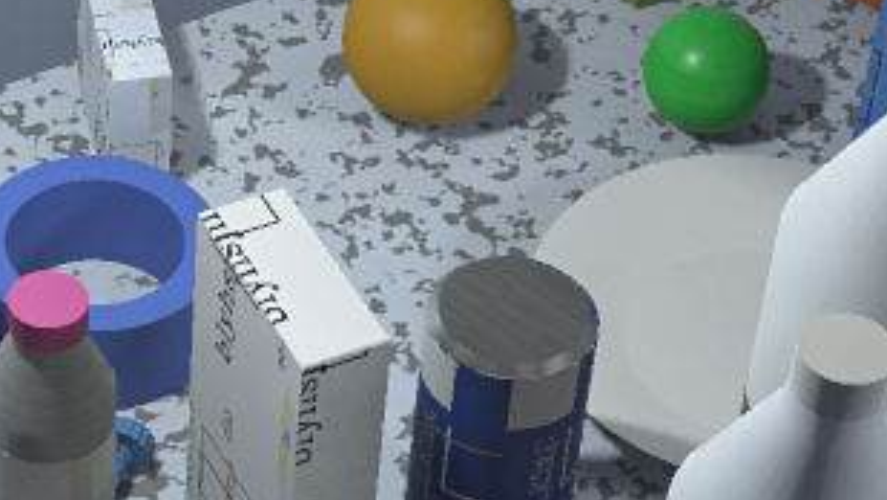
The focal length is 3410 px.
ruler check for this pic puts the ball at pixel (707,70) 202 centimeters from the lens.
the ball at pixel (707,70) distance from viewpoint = 202 centimeters
